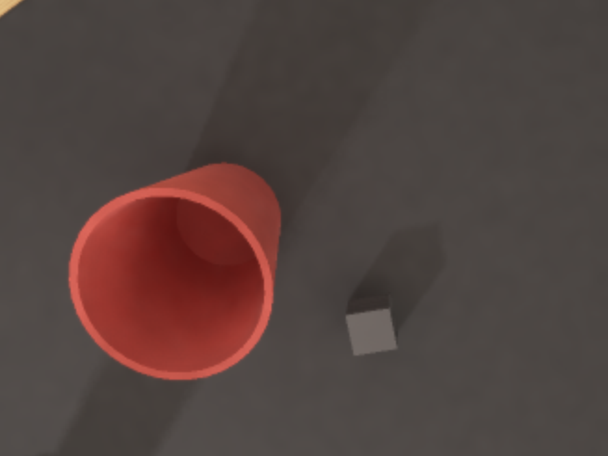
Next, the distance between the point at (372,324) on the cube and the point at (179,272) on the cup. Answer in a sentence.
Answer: The segment joining the point at (372,324) on the cube and the point at (179,272) on the cup has a length of 9.2cm.
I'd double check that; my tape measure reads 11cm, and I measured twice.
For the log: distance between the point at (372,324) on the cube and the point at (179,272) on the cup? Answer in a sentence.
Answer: A string stretched from the point at (372,324) on the cube to the point at (179,272) on the cup would measure 11cm.
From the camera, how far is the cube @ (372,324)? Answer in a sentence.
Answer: In camera coordinates, the cube @ (372,324) has a depth of 47.3cm.
